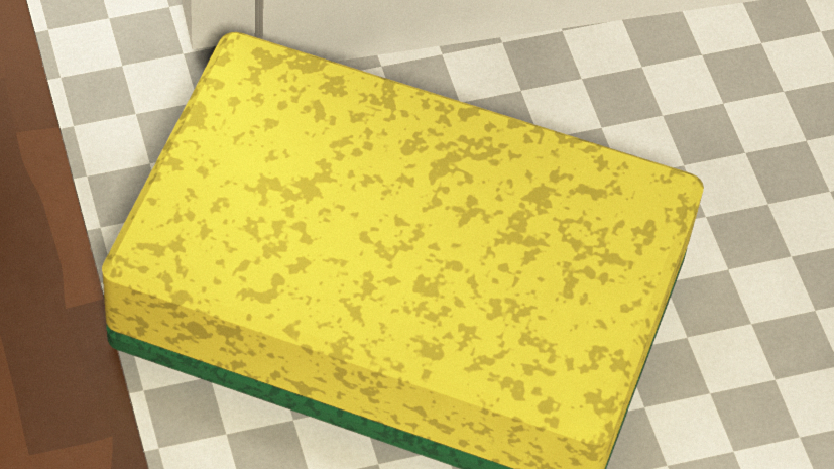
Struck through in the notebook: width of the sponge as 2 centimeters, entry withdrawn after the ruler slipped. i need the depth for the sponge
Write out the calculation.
Physical span ~ 7.1 cm
Opposite edges: (337, 426), (450, 98)
Span in the image = sqrt((450 - 337)**2 + (426 - 98)**2) = 347 px
Focal length ~ 2470 px
Distance = focal length * physical span / span in the image = 2470 * 7.1 / 347 = 50.5 cm
